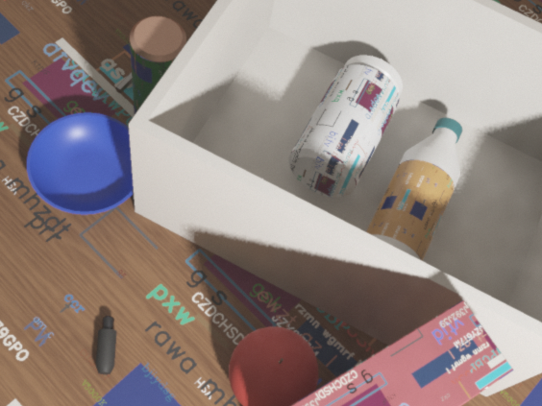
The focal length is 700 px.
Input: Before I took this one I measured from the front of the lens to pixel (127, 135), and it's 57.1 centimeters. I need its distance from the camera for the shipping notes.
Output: 57.1 centimeters
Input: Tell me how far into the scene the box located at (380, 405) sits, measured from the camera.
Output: 37.1 centimeters
